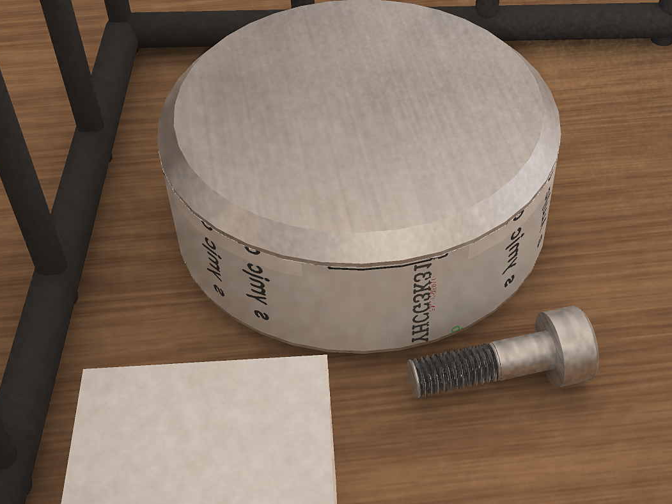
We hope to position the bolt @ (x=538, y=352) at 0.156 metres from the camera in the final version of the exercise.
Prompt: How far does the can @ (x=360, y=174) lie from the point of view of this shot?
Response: 0.191 metres

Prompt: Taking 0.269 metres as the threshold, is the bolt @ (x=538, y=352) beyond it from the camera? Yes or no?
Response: no

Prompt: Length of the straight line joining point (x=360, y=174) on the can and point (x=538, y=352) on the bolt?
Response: 0.049 metres

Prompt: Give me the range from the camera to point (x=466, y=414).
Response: 0.194 metres

